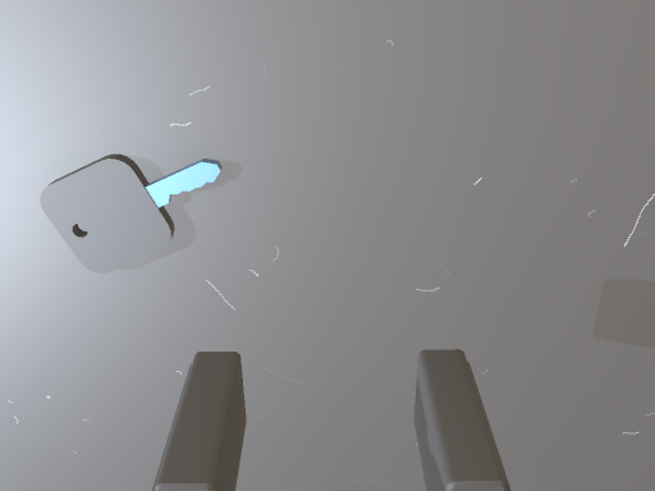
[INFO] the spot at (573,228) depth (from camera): 16 centimetres.
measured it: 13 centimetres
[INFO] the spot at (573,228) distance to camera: 13 centimetres.
